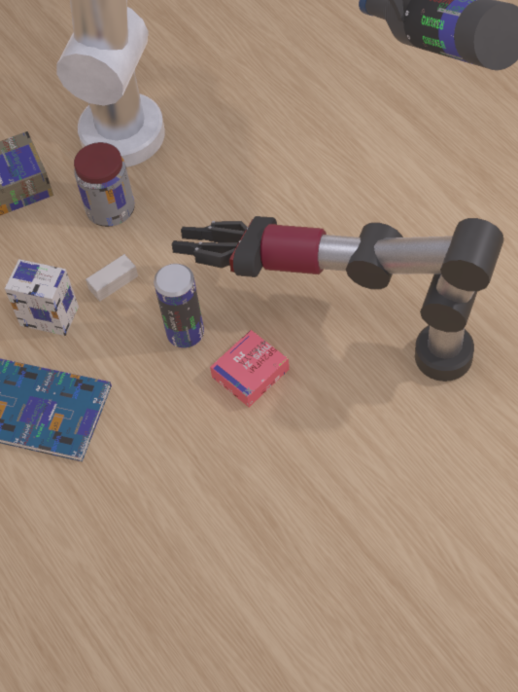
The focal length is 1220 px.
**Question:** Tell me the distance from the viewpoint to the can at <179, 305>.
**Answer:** 5.2 ft

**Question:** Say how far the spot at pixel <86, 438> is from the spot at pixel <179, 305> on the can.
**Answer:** 0.7 ft

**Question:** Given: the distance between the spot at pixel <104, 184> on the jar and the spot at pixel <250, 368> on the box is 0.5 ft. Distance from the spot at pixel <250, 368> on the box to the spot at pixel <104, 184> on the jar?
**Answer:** 0.5 ft

